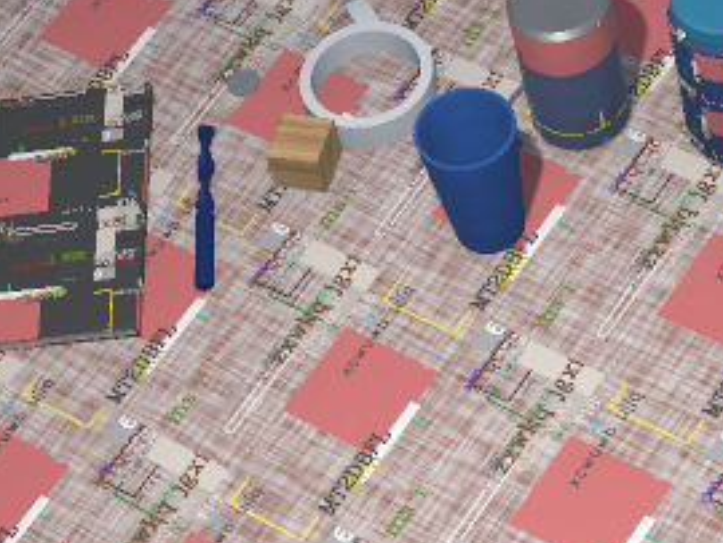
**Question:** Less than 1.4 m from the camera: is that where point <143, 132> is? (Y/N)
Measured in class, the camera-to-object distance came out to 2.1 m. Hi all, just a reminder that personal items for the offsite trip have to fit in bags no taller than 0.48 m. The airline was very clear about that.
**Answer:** N.

